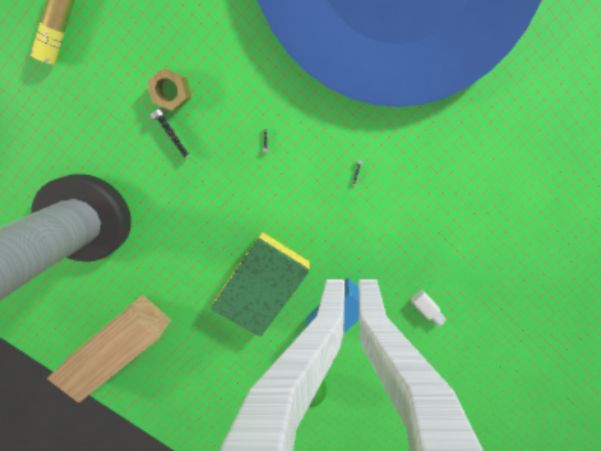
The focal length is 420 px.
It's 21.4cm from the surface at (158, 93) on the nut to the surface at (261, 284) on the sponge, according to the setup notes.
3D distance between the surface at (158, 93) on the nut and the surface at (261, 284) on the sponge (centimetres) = 21.4
